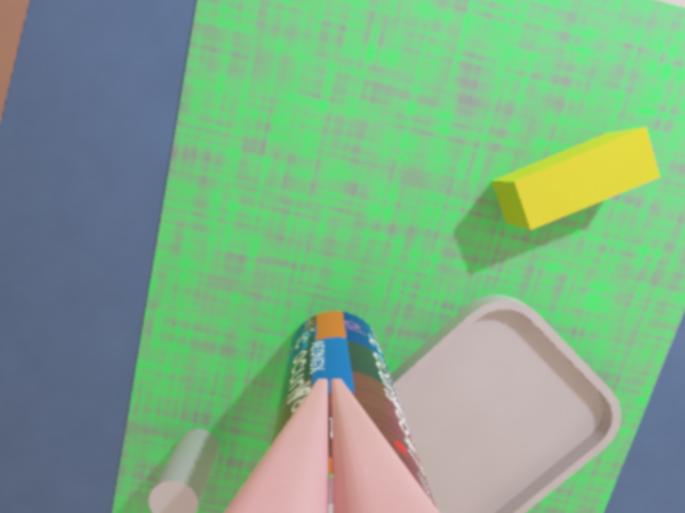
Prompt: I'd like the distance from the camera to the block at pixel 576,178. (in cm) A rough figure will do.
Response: It's roughly 20 cm from the lens.

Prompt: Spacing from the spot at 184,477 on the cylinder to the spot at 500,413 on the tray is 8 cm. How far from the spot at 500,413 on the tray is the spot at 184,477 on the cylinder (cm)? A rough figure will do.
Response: Straight line: 8 cm.

